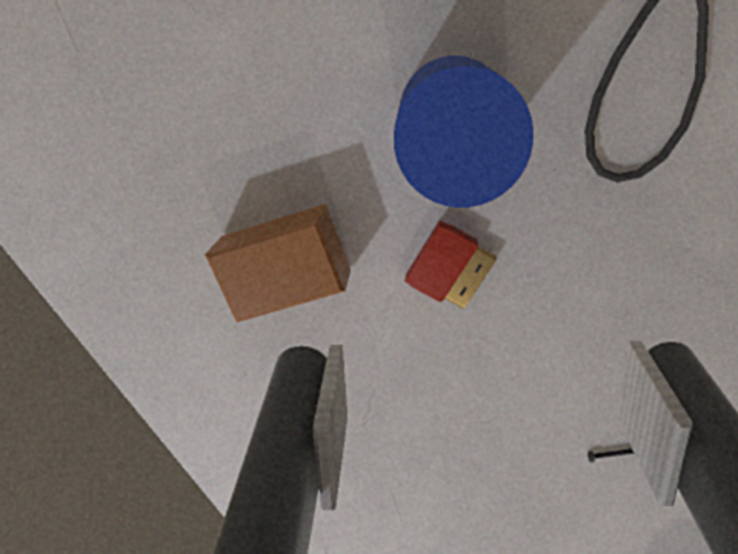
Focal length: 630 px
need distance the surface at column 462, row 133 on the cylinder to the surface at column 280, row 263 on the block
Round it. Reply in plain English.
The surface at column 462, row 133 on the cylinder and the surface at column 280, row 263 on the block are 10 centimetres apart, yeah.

The surface at column 462, row 133 on the cylinder and the surface at column 280, row 263 on the block are 10 centimetres apart.

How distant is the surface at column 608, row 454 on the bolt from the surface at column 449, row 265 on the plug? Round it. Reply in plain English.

Measured in 3D, the distance from the surface at column 449, row 265 on the plug to the surface at column 608, row 454 on the bolt is 14 centimetres.

